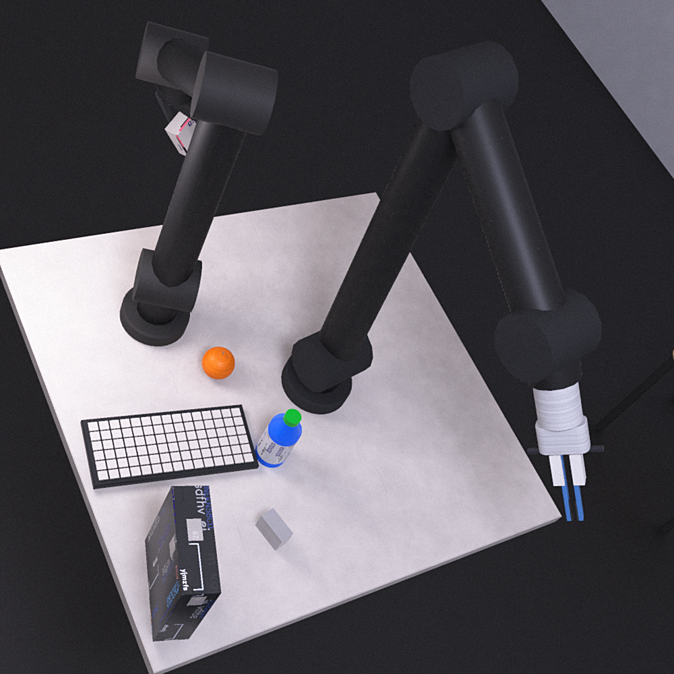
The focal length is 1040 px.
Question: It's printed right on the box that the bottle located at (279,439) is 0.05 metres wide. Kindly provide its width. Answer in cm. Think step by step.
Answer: True size = 5.0 cm, as given
There's nothing to calculate: the width is 5.0 cm.
